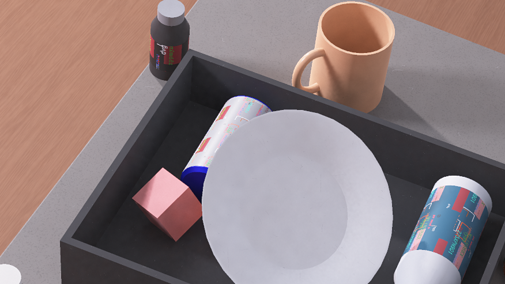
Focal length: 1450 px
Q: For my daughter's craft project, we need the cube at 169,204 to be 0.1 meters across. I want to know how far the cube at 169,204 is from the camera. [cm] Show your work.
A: Real span: about 6.3 cm
Edges: (147, 182), (191, 226)
Apparent span = sqrt((191 - 147)^2 + (226 - 182)^2) = 62 px
Distance from the camera = focal length * real span / apparent span = 1450 * 6.3 / 62 = 147.3 cm
